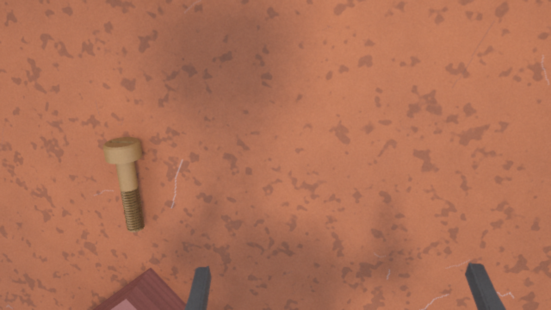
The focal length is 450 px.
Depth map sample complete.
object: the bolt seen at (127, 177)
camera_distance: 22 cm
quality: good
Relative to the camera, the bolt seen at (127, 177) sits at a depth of 22 cm.
